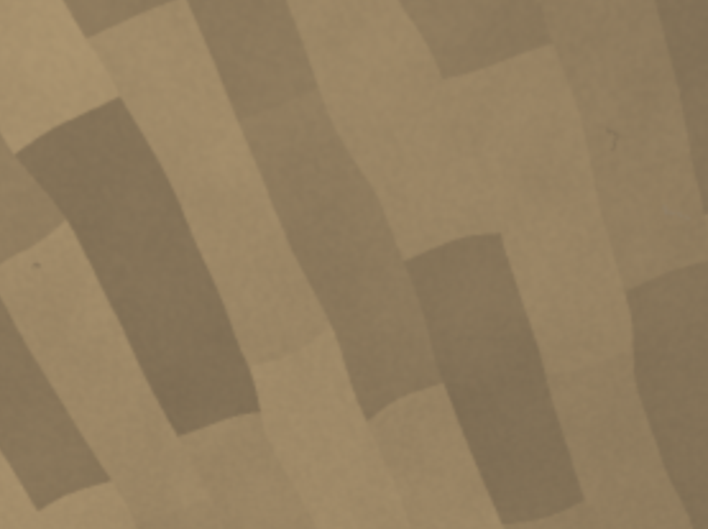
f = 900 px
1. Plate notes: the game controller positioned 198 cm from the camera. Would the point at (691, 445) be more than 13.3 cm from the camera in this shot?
nope
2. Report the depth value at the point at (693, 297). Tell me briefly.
The point at (693, 297) has a depth from the camera of 10.6 cm.
